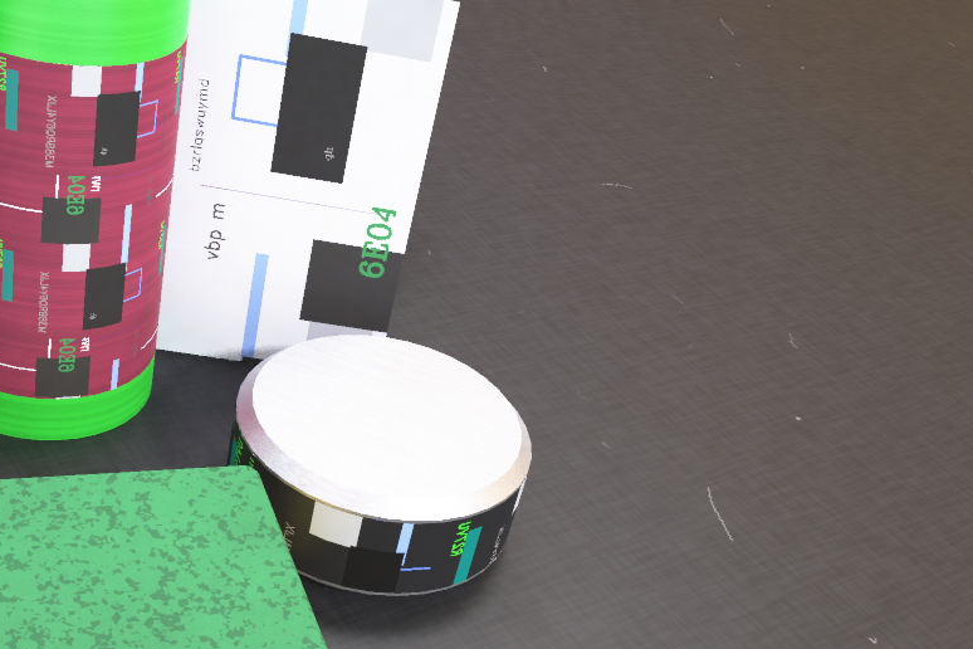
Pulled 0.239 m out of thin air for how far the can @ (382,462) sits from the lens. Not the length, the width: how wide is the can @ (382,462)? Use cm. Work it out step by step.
Distance from the camera ≈ 37.0 cm
Edges: (233, 425), (517, 506)
Size in pixels = √((517 − 233)² + (506 − 425)²) = 295 px
Focal length ≈ 1350 px
Real size = distance from the camera × size in pixels ÷ focal length = 37.0 × 295 ÷ 1350 = 8.1 cm
